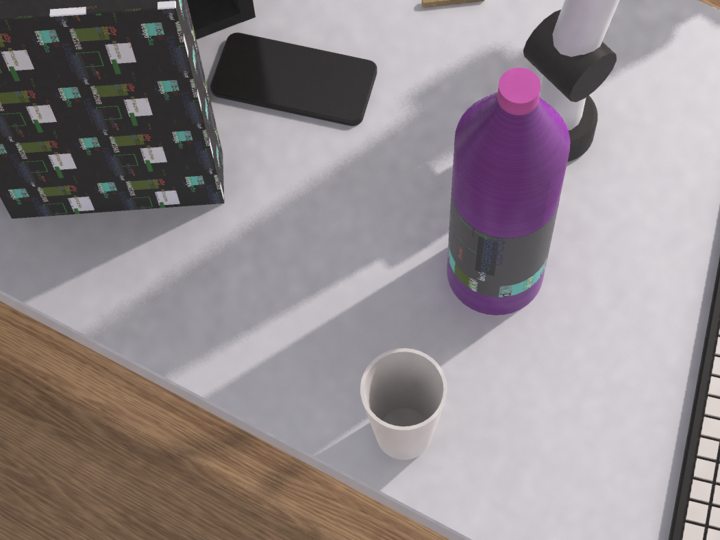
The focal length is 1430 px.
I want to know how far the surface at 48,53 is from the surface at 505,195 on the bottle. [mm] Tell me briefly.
Just about 363 mm.
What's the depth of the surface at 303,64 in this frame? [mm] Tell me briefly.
I'd estimate 1387 mm.
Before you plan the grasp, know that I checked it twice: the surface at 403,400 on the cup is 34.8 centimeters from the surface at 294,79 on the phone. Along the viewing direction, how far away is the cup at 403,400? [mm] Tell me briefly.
1227 mm from the camera.
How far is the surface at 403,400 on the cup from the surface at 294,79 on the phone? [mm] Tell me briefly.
No need to estimate: it's 348 mm.
